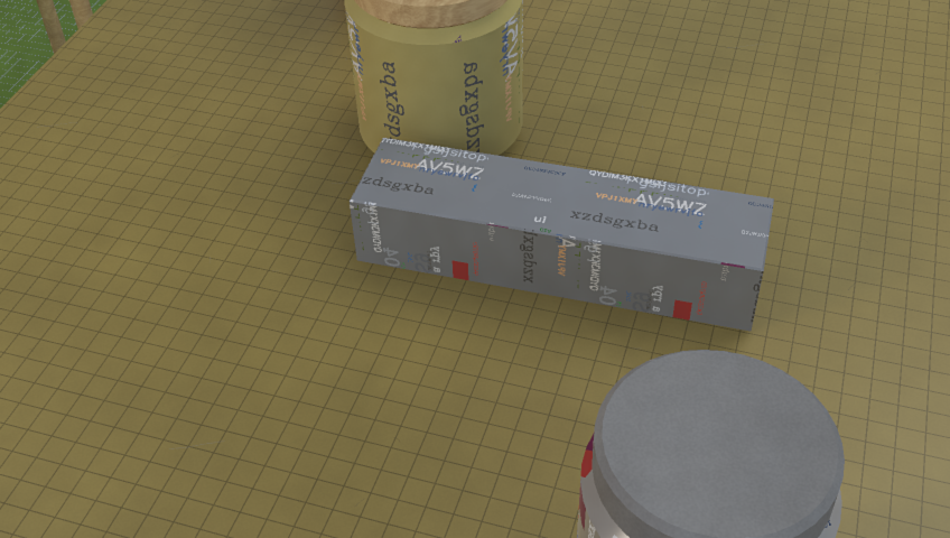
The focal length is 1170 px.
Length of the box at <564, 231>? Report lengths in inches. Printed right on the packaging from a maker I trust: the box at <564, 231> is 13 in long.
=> 13 in.
